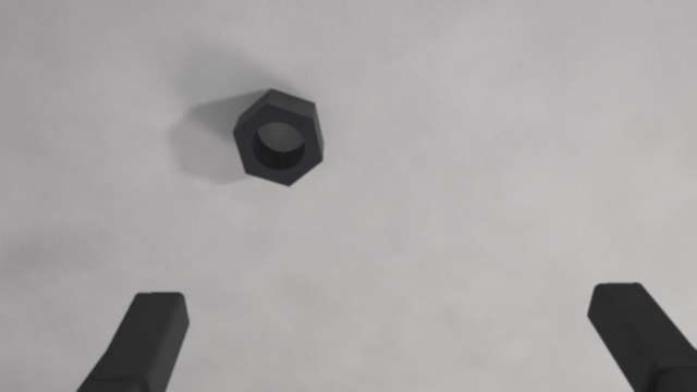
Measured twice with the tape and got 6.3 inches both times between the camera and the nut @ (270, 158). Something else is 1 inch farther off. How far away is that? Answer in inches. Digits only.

7.3

